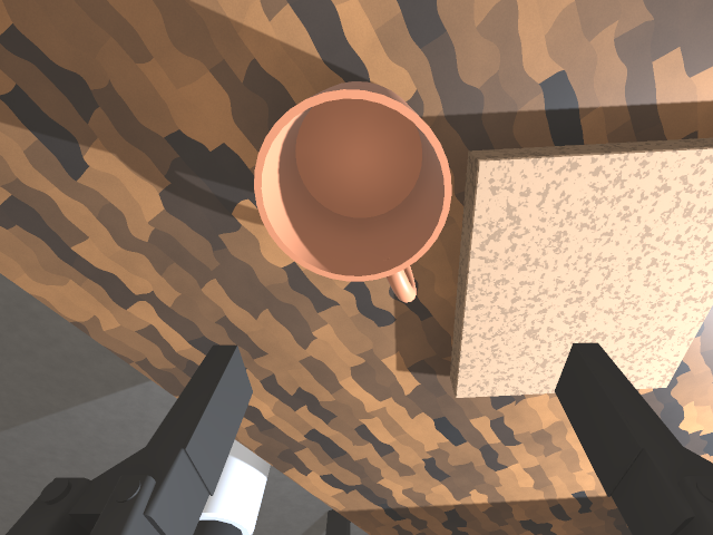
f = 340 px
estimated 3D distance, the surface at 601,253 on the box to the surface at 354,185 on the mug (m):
0.164
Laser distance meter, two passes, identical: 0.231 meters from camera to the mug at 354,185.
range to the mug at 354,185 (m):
0.231
